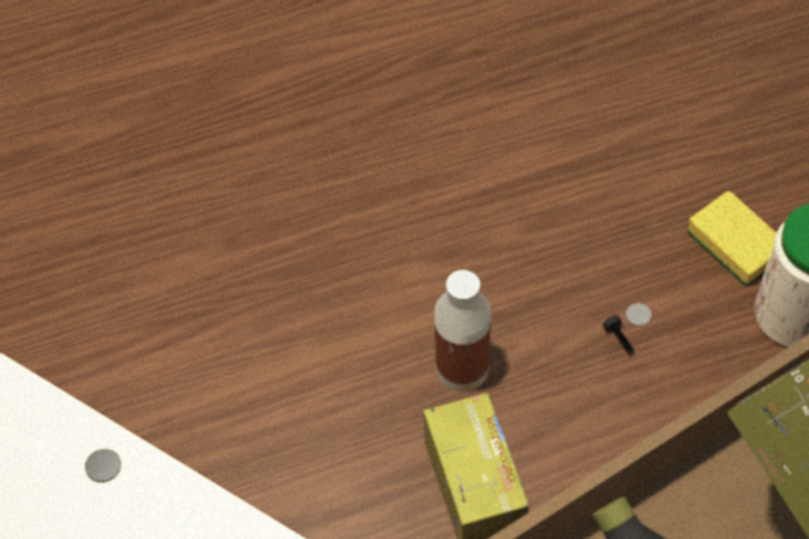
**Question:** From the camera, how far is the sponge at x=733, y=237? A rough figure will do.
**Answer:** Approx. 5 ft.

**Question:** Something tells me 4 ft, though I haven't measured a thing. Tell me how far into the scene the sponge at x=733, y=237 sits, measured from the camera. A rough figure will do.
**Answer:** Approx. 5 ft.

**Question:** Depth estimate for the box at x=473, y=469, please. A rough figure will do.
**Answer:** Approx. 5 ft.

